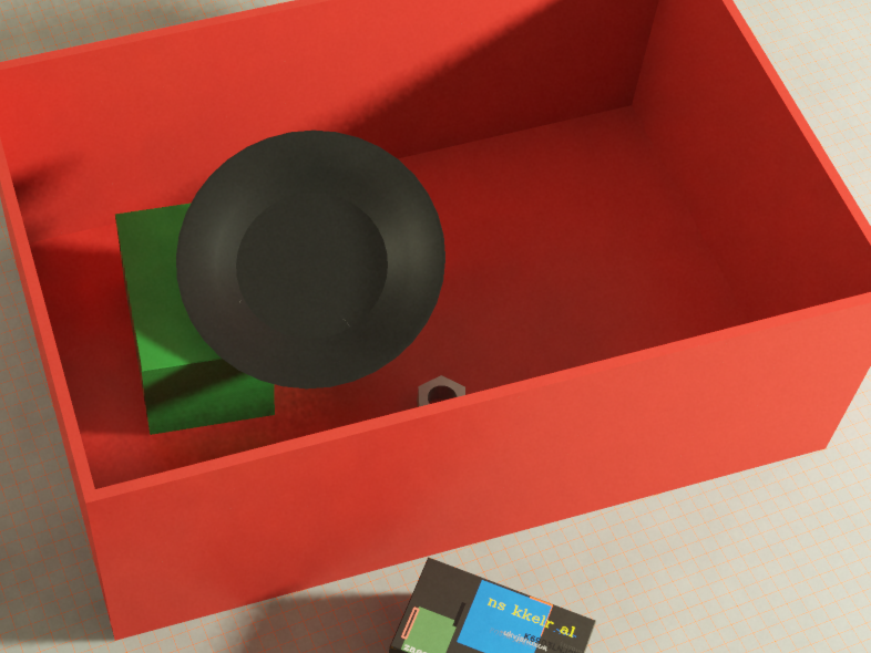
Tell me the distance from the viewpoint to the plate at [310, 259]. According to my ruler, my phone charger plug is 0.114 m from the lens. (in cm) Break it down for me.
Real size: about 20.9 cm
Opposite edges: (176, 259), (444, 259)
Size in pixels = 444 - 176 = 268 px
Focal length: about 1660 px
Distance = focal length * real size / size in pixels = 1660 * 20.9 / 268 = 129.5 cm
